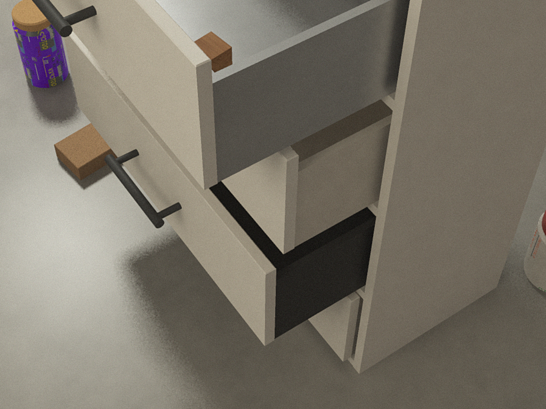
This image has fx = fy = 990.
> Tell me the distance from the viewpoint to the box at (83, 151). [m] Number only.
1.339
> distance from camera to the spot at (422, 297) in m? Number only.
1.118
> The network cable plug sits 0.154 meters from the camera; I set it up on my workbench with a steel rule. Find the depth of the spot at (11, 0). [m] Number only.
1.568
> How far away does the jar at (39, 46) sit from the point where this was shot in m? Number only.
1.378
